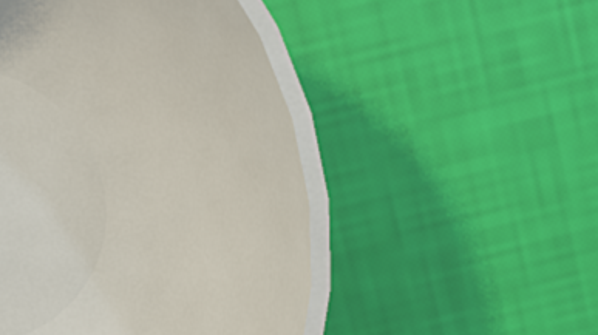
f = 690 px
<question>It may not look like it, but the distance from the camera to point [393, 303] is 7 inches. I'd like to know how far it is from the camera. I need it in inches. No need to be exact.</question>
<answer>7 inches</answer>
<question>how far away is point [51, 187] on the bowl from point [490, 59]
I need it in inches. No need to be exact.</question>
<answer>4 inches</answer>
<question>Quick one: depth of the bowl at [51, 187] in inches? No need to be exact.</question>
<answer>7 inches</answer>
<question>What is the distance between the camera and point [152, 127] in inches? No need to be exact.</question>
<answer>6 inches</answer>
